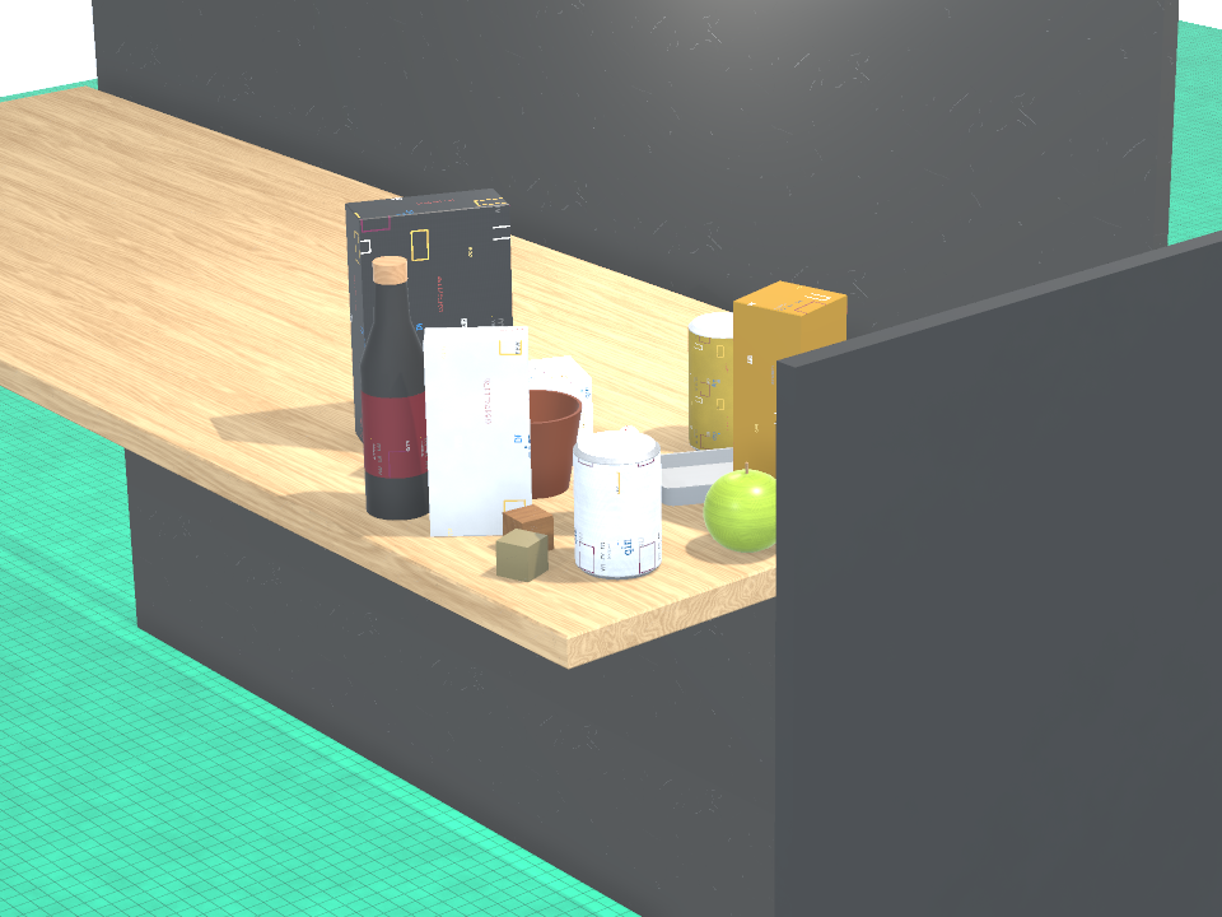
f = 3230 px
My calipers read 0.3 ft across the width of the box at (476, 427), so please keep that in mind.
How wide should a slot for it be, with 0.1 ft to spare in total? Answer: 0.4 ft
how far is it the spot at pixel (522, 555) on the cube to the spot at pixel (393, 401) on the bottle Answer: roughly 0.7 ft
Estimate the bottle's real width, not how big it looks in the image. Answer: roughly 0.2 ft
